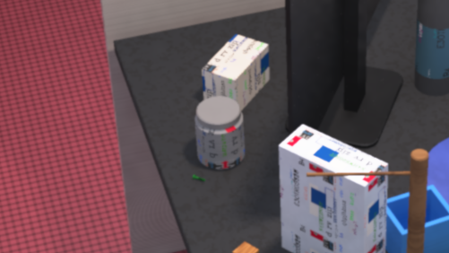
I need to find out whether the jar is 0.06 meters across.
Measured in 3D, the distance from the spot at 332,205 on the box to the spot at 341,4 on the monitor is 0.4 meters.
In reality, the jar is 0.08 meters wide.
